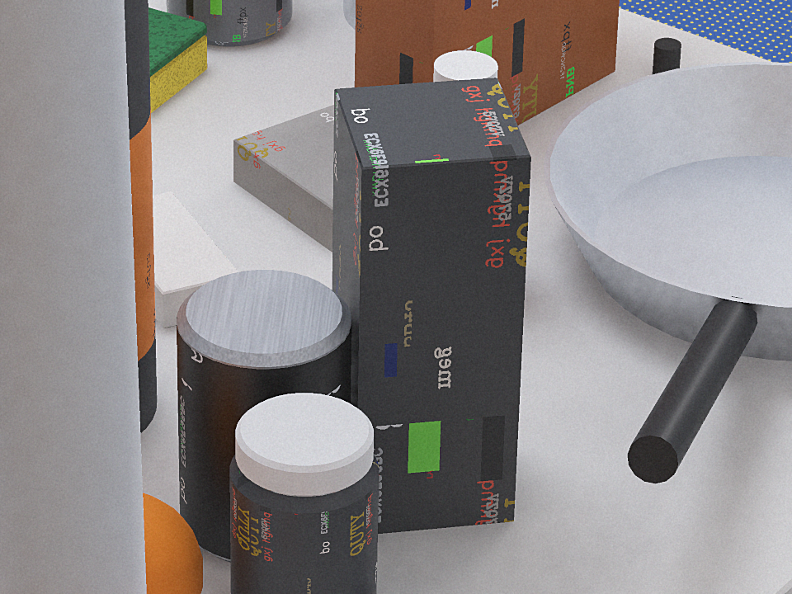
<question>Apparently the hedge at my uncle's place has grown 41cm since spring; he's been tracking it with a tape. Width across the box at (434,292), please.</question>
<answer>About 7cm.</answer>
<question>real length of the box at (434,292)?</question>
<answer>around 20cm</answer>
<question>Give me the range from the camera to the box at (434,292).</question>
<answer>Maybe 140cm.</answer>
